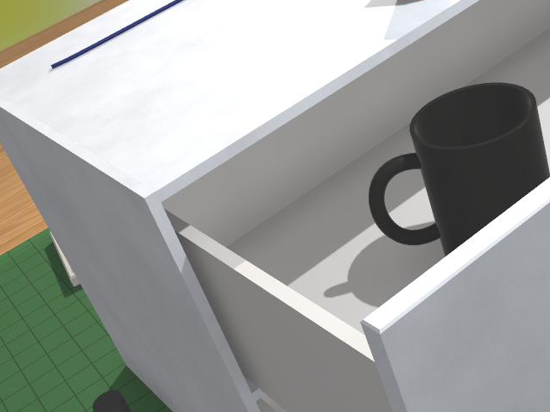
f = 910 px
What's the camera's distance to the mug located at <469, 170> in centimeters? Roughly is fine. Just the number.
51
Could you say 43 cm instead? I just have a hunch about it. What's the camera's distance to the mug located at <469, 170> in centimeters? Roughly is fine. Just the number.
51
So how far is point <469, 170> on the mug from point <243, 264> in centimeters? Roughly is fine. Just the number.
15
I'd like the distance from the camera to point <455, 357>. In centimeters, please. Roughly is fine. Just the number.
36
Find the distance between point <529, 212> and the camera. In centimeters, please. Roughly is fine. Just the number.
37
